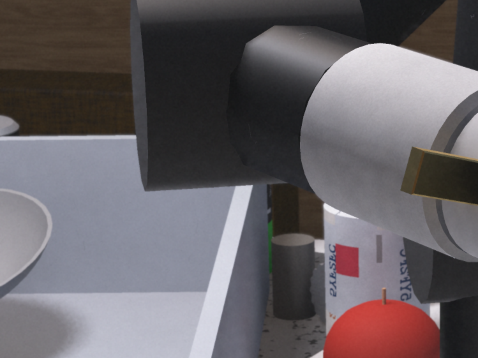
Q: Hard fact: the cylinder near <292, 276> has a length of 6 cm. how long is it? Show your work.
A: Physical size ≈ 6.0 cm (given)
Answer: 6.0 cm
